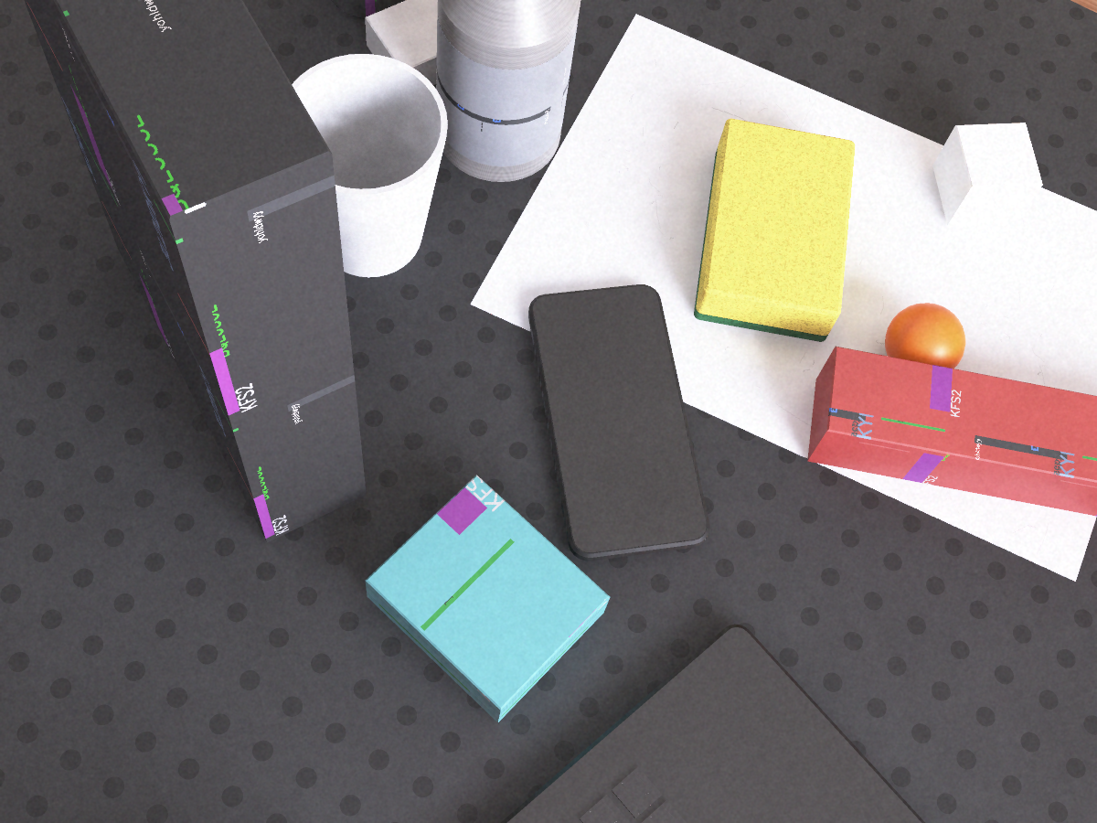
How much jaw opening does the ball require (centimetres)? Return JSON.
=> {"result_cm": 4}
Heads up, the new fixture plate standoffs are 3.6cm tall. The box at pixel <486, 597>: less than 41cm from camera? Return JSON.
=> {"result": false}
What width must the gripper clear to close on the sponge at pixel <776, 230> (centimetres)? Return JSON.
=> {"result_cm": 7}
